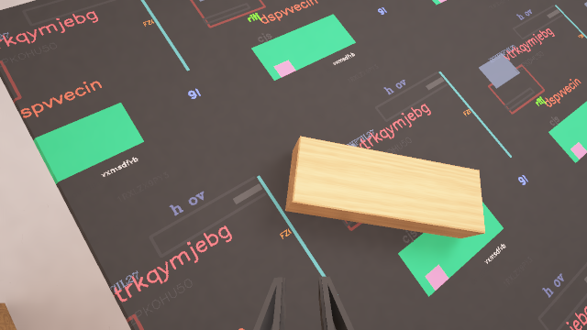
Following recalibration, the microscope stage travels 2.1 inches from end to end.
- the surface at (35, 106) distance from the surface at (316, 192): 7 inches
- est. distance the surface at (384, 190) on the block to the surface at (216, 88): 5 inches
